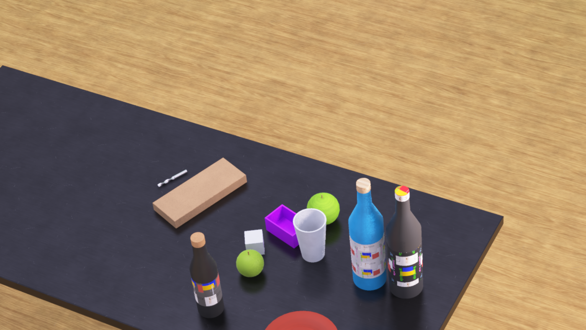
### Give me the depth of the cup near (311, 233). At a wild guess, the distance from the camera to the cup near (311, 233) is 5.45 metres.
3.1 metres.

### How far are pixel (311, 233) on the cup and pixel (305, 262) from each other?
0.11 metres.

